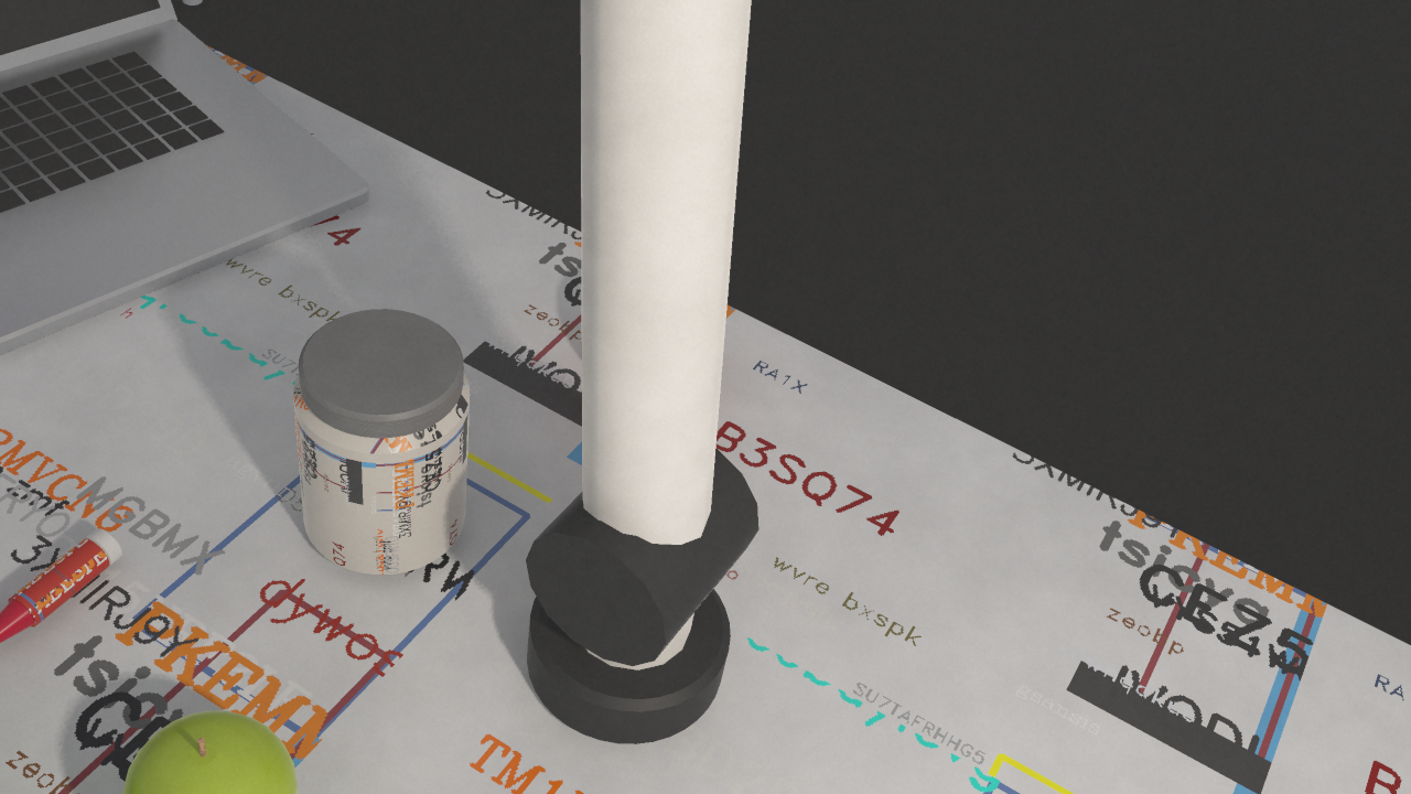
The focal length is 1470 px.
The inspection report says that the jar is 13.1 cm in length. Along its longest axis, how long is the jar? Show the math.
Real size = 13.1 cm (from the question)
There's nothing to calculate: the length is 13.1 cm.
